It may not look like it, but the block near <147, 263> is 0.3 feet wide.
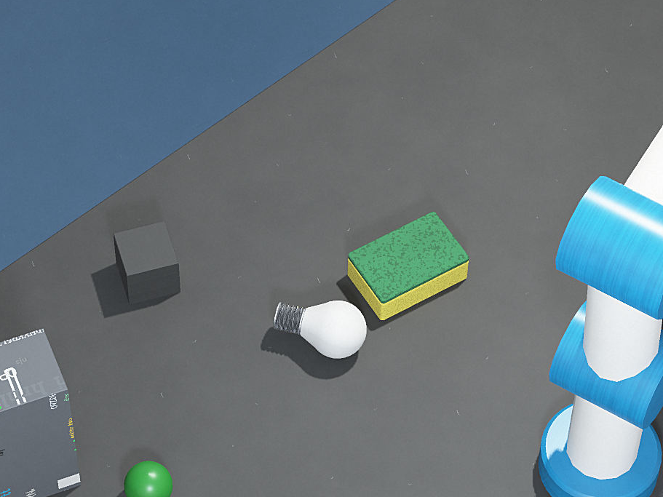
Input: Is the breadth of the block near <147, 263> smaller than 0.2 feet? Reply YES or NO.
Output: NO
